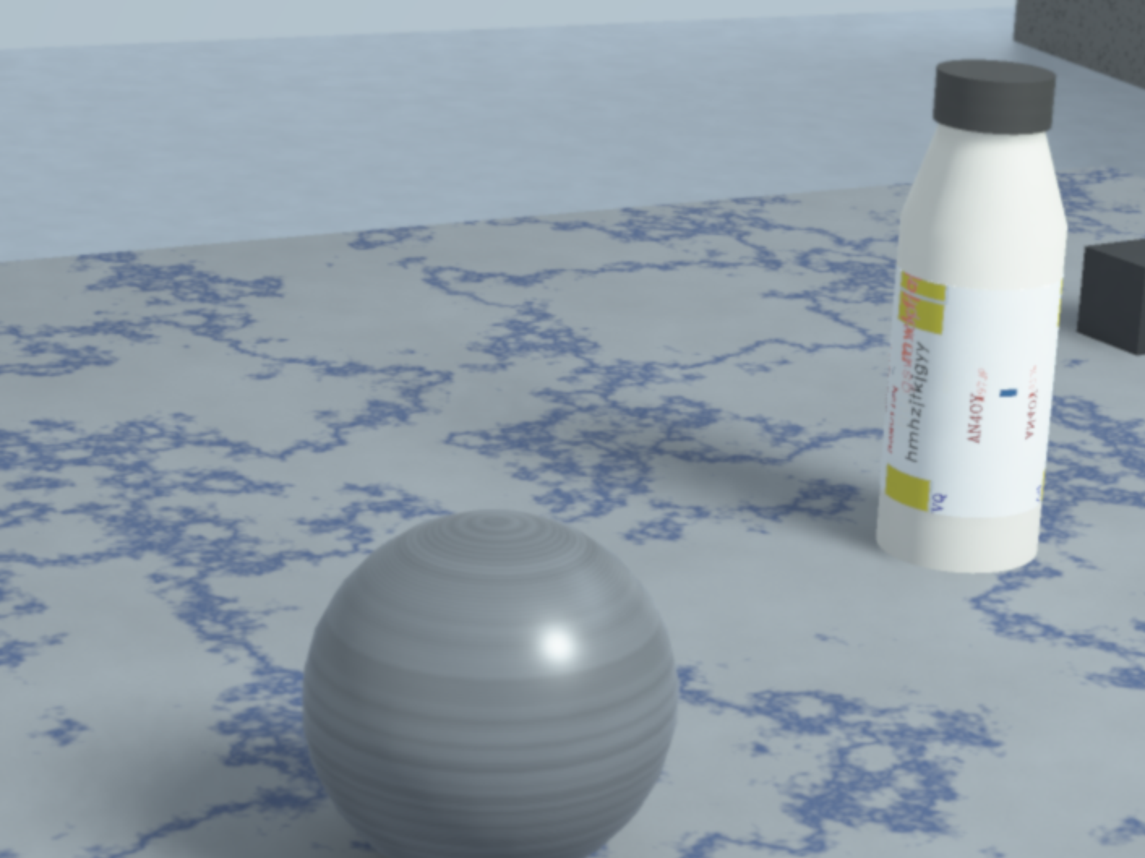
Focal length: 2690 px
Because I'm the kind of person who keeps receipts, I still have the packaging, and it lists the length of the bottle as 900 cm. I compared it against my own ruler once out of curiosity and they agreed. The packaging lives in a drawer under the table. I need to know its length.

900 cm can't be right. It looks like about 12.9 cm.

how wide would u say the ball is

approx. 6.8 cm

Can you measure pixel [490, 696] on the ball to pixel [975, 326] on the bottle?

approx. 22.5 cm

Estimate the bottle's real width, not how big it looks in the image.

approx. 4.2 cm

